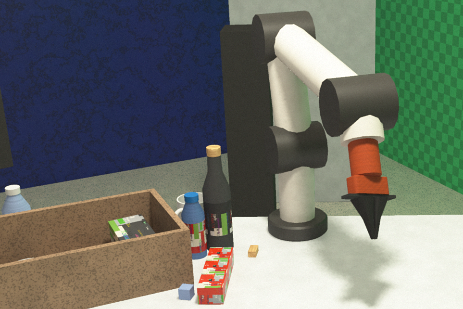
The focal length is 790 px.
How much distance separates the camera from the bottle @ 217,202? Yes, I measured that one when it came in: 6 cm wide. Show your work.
Real size = 6.0 cm (given)
Edges: (203, 198), (230, 196)
Size in the image = sqrt((230 - 203)^2 + (198 - 196)^2) = 27 px
Distance from the camera = focal length * real size / size in the image = 790 * 6.0 / 27 = 175.6 cm
